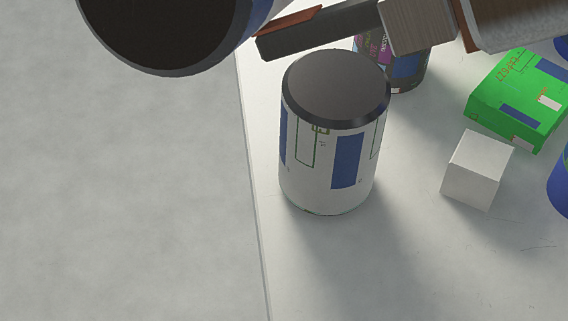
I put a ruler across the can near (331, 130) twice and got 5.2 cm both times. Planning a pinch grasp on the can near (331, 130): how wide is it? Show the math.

Actual span ≈ 5.2 cm (from the question)
So the width is 5.2 cm.
